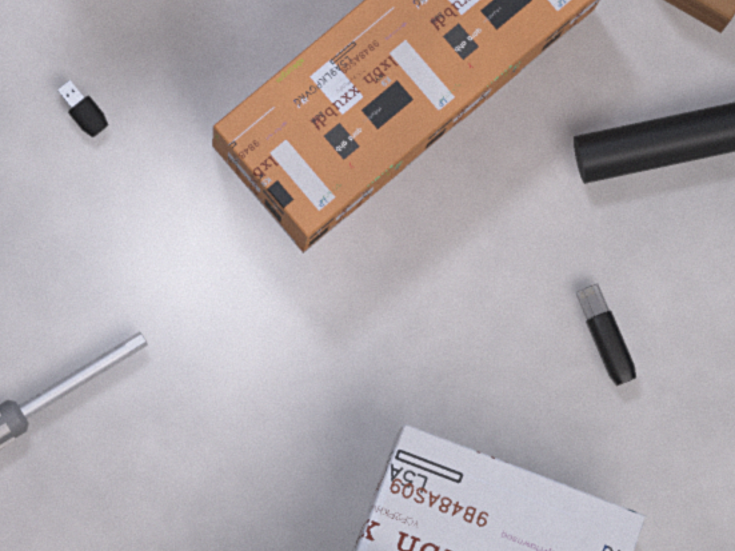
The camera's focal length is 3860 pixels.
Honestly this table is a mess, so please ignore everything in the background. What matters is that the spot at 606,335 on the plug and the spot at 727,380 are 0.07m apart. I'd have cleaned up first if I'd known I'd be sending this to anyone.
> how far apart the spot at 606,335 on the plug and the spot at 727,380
It comes to 0.07m.
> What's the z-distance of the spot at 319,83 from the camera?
The depth is 1.97m.
